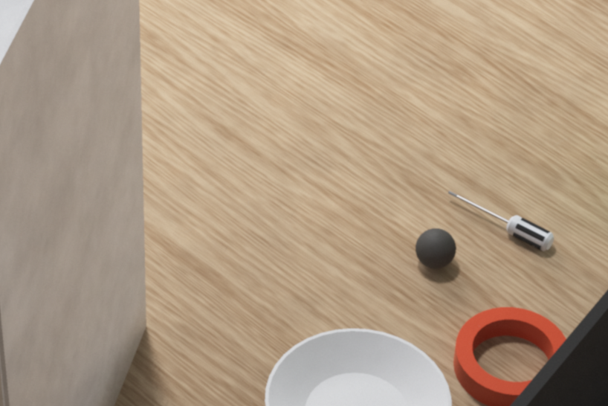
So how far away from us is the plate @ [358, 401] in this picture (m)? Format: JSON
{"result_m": 1.95}
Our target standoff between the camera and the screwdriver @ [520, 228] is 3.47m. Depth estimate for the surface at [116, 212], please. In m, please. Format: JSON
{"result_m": 1.79}
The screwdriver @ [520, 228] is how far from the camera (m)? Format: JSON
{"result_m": 2.09}
